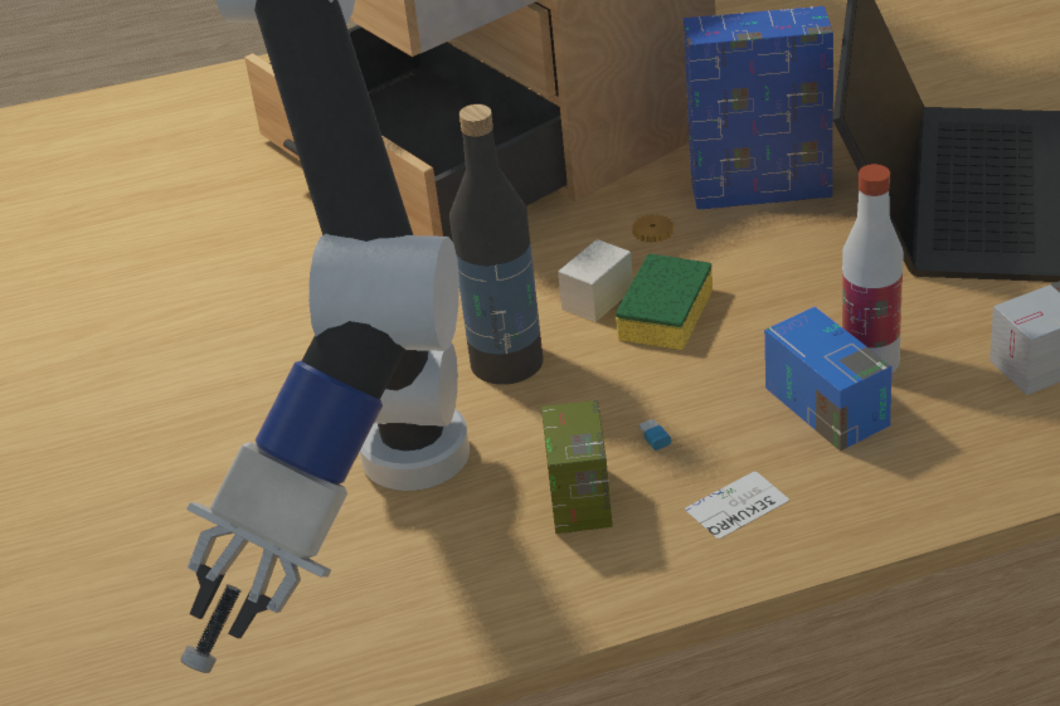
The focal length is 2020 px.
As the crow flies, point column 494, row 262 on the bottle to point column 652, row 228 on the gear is 33 centimeters.
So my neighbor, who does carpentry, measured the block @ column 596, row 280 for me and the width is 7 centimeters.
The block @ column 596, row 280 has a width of 7 centimeters.
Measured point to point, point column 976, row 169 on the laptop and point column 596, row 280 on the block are 53 centimeters apart.
